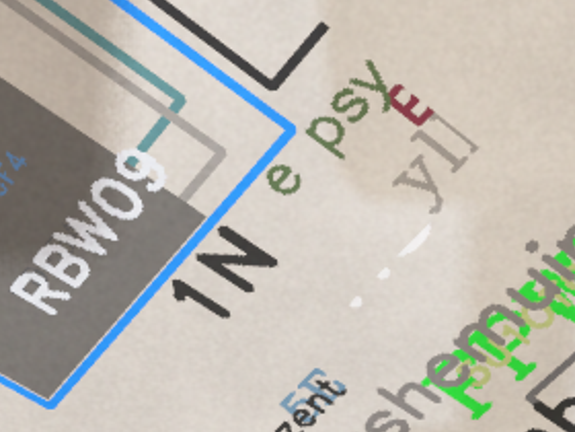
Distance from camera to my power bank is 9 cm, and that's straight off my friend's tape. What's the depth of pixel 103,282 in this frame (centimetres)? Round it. 12 cm
